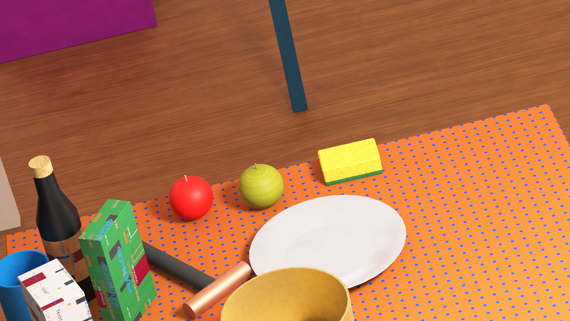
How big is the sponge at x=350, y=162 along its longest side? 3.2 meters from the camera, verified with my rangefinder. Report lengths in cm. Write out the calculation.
Depth ≈ 320.0 cm, as given
Endpoints: (321, 168), (379, 155)
Size in pixels = √((379 - 321)² + (168 - 155)²) = 59 px
Focal length ≈ 1830 px
Physical size = depth × size in pixels / focal length = 320.0 × 59 / 1830 = 10.3 cm
